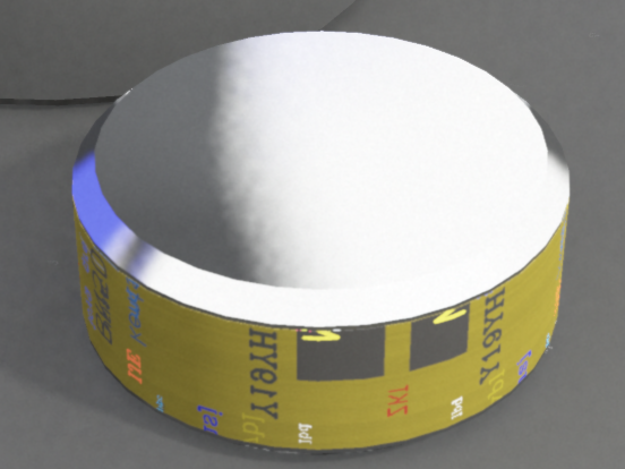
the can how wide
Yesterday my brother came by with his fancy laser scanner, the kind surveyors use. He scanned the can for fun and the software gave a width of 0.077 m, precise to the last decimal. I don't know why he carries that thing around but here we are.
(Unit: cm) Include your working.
Real size = 7.7 cm (as stated)
Answer: 7.7 cm
